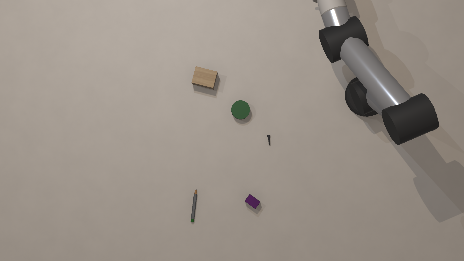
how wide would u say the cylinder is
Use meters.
Roughly 0.05 metres

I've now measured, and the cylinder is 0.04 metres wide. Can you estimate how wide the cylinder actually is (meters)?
0.04 metres

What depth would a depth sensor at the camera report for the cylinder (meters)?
Roughly 1.42 metres

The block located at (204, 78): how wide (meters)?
Roughly 0.05 metres

